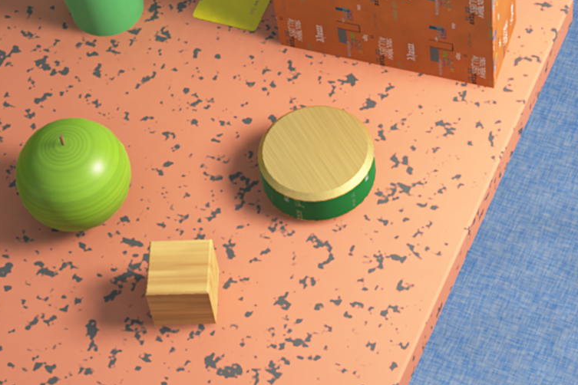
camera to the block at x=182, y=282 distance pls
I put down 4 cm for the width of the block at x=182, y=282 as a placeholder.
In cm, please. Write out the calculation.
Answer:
True size ≈ 5.0 cm
Edges: (146, 282), (218, 282)
Size in pixels = 218 - 146 = 72 px
Focal length ≈ 1980 px
Depth = focal length × true size / size in pixels = 1980 × 5.0 / 72 = 137.5 cm
